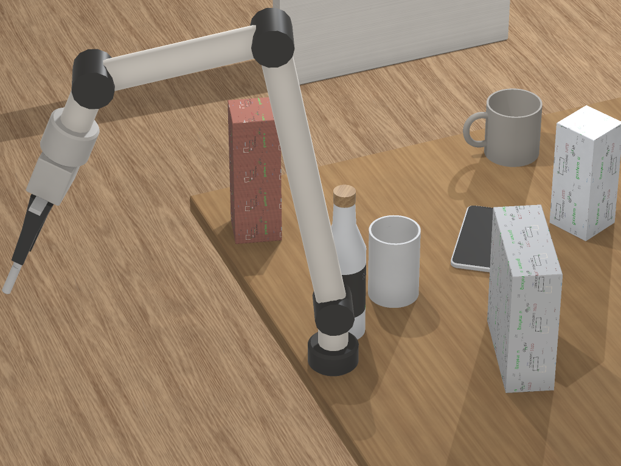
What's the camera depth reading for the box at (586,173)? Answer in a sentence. In camera coordinates, the box at (586,173) has a depth of 3.3 meters.
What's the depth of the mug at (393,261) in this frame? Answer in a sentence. The camera is separated from the mug at (393,261) by 3.2 meters.
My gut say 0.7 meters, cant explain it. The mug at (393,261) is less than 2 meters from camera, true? nope
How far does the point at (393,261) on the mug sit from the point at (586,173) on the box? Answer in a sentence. The Euclidean distance from the point at (586,173) on the box to the point at (393,261) on the mug measures 0.3 meters.
